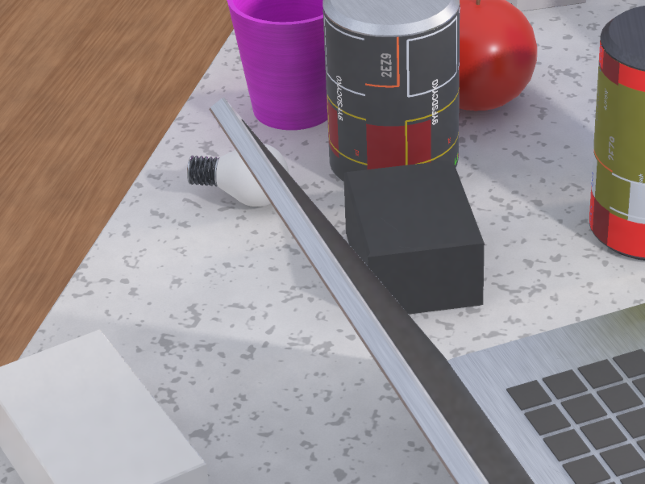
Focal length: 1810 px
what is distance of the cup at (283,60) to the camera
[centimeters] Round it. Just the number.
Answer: 104
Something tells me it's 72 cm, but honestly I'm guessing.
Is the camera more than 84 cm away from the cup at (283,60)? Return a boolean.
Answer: True
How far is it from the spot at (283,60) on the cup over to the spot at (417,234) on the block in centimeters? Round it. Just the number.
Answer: 17
